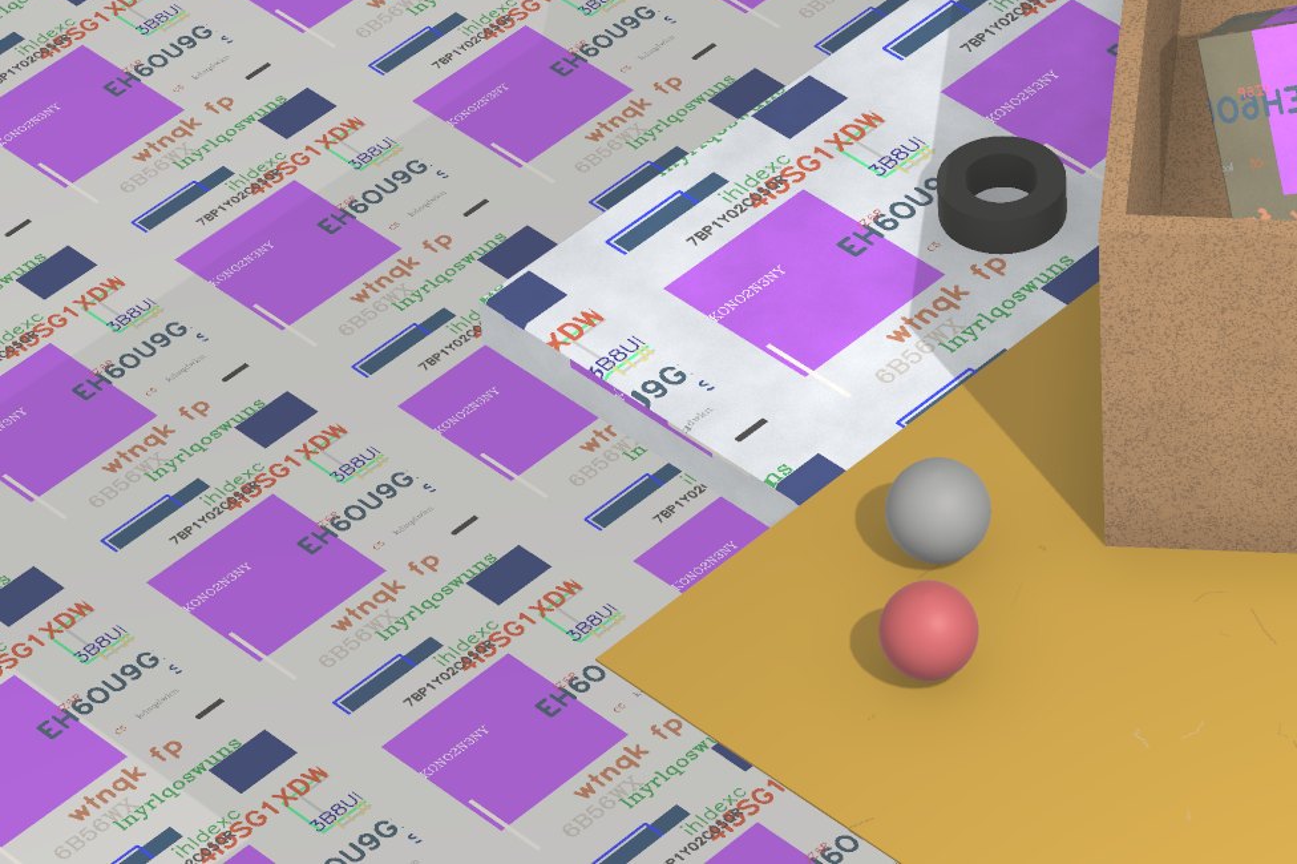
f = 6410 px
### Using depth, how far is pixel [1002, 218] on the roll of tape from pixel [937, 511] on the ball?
A string stretched from pixel [1002, 218] on the roll of tape to pixel [937, 511] on the ball would measure 0.2 m.

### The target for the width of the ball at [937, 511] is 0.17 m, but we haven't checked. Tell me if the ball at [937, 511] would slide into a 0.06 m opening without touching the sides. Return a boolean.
True

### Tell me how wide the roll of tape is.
Width-wise, the roll of tape comes in at 0.05 m.

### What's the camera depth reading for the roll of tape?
Seen from the camera, the roll of tape lies at a depth of 2.72 m.

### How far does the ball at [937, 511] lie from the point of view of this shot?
The distance from the camera to the ball at [937, 511] is 2.56 m.

